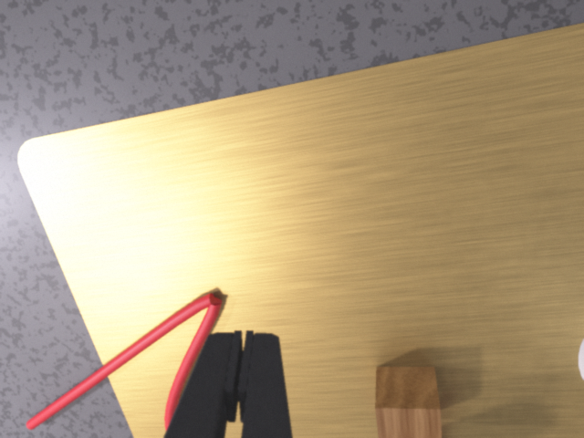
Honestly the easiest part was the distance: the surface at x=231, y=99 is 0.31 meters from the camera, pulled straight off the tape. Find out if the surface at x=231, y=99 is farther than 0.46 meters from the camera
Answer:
No
